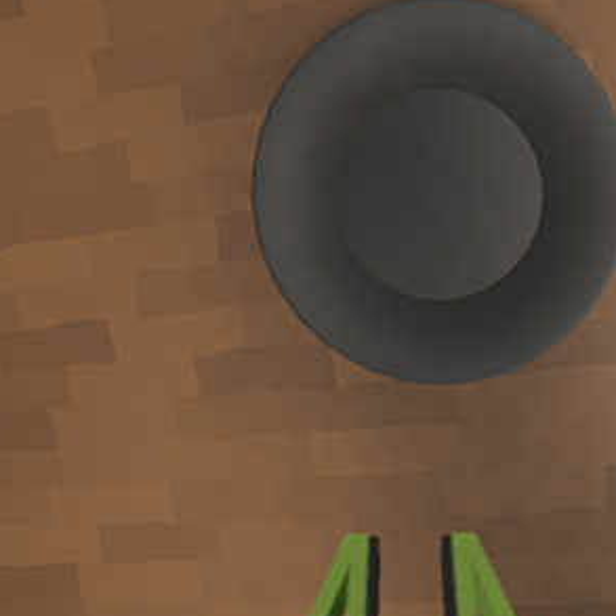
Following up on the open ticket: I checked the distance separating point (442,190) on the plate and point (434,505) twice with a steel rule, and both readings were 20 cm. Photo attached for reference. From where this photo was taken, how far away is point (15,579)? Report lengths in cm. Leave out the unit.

60.8

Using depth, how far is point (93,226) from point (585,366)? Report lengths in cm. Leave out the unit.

33.5

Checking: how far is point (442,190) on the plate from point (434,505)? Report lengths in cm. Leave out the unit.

20

